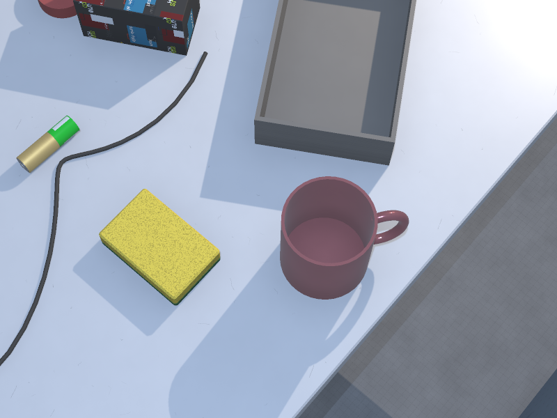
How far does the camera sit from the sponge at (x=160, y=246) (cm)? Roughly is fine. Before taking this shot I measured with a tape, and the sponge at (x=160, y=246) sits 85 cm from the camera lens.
85 cm
